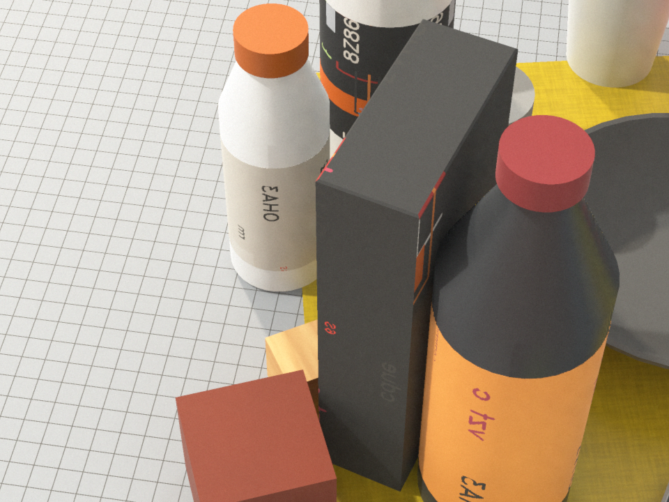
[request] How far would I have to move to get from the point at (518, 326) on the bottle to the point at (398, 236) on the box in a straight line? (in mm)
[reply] ~49mm
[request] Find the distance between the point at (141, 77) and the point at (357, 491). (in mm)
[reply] ~272mm
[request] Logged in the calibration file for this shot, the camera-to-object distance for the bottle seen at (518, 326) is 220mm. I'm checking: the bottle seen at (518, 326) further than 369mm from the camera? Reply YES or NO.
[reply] NO
